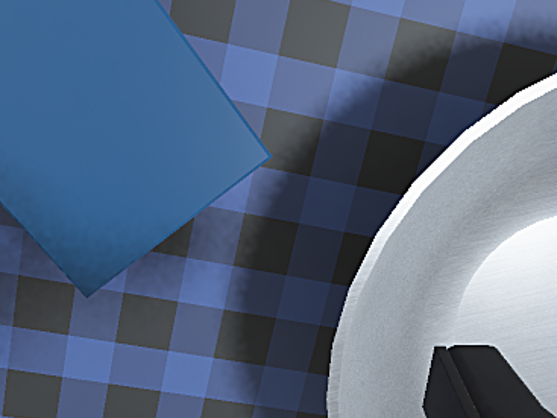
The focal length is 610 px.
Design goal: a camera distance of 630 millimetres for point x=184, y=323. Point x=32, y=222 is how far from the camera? ~144 millimetres.
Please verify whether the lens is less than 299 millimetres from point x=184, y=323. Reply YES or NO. YES.
